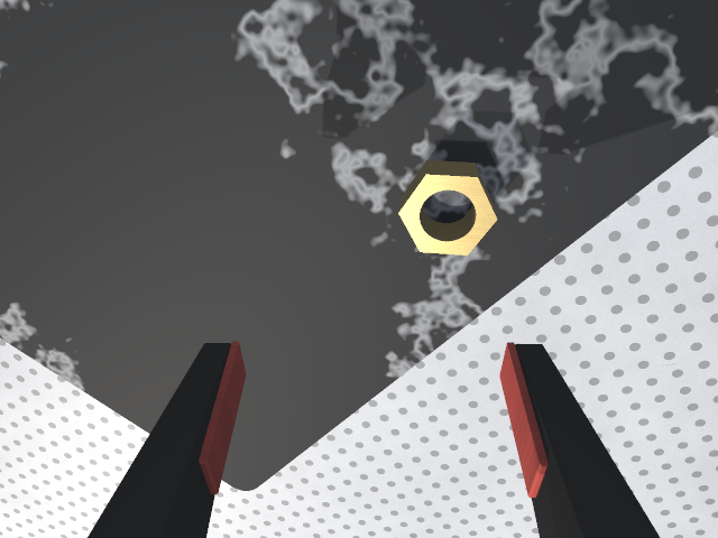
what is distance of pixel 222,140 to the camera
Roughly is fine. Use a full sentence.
Pixel 222,140 has a depth from the camera of 0.17 meters.
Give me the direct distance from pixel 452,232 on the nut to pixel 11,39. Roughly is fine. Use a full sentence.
A string stretched from pixel 452,232 on the nut to pixel 11,39 would measure 0.15 meters.
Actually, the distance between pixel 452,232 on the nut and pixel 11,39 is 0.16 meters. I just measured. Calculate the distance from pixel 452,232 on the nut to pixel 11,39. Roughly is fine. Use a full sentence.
A string stretched from pixel 452,232 on the nut to pixel 11,39 would measure 0.16 meters.
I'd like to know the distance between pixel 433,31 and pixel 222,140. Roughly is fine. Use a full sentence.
The segment joining pixel 433,31 and pixel 222,140 has a length of 0.08 meters.
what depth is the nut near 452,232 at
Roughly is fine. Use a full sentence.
The depth at the nut near 452,232 is 0.18 meters.
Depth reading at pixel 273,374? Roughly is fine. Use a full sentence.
Pixel 273,374 is at a depth of 0.24 meters.
